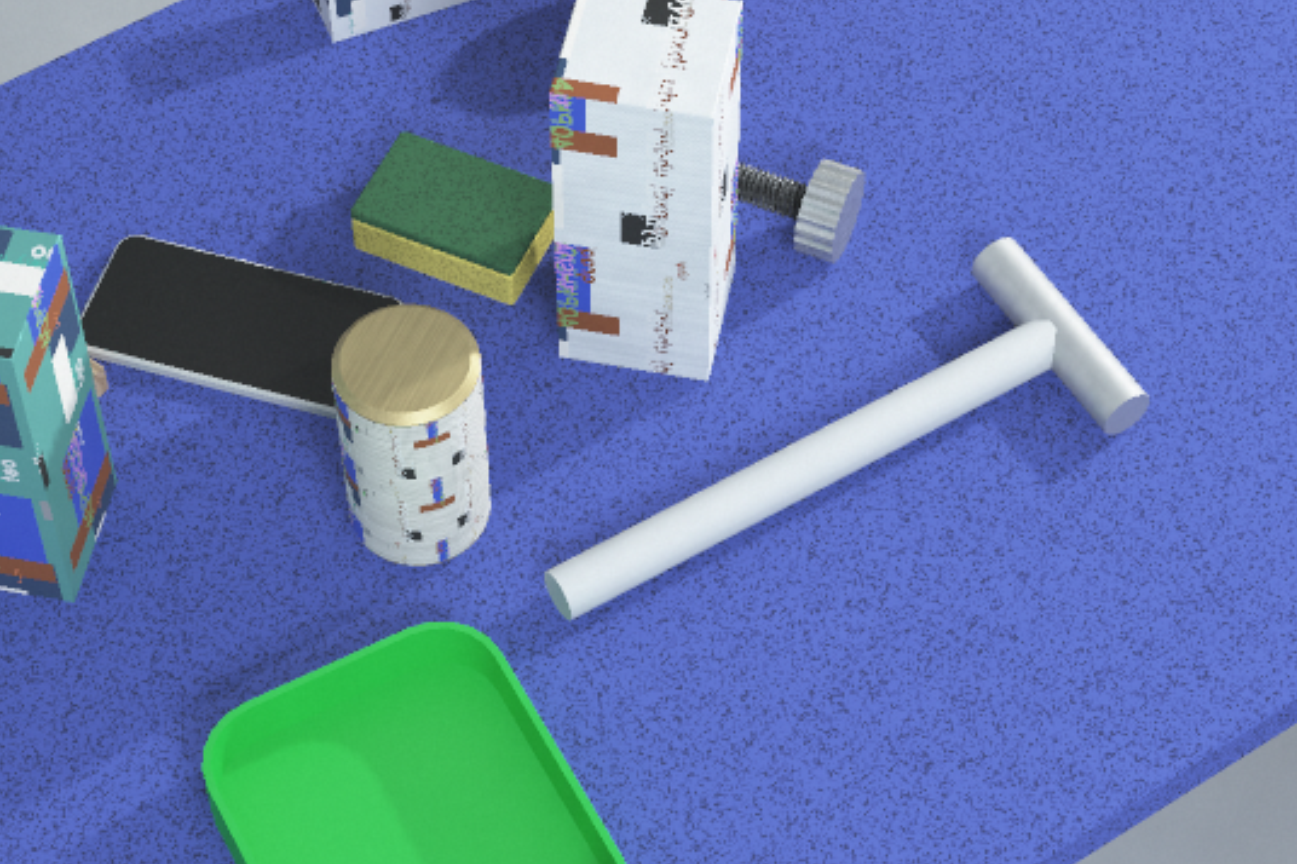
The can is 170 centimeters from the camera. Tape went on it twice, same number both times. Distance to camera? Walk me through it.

Depth = 170.0 cm, as given
Answer: 170.0 cm
